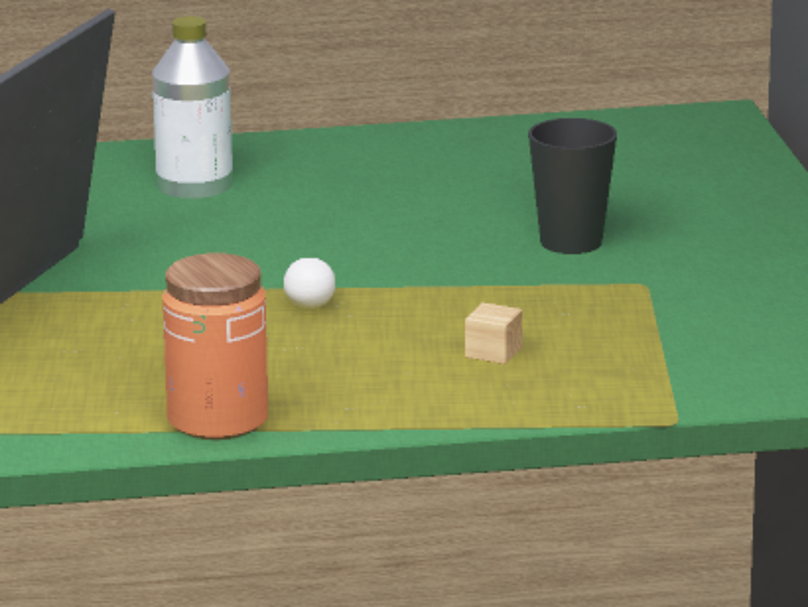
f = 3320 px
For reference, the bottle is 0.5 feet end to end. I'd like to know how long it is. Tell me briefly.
0.5 feet.
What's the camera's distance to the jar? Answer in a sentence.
That's 7.6 feet.
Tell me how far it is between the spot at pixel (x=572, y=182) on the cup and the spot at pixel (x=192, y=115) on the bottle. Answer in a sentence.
It comes to 1.1 feet.
